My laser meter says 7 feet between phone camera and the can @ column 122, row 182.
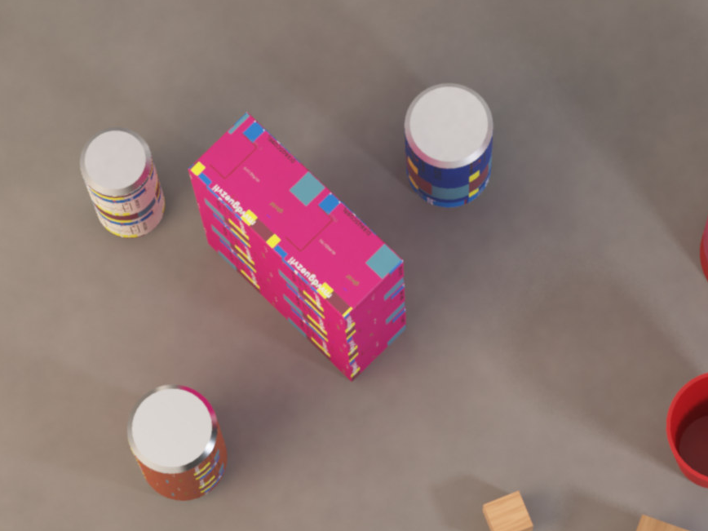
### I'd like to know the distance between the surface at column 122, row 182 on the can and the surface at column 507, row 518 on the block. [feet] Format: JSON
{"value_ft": 1.1}

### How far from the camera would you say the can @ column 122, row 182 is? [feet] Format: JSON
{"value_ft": 7}

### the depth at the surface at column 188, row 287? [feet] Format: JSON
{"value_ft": 7.3}

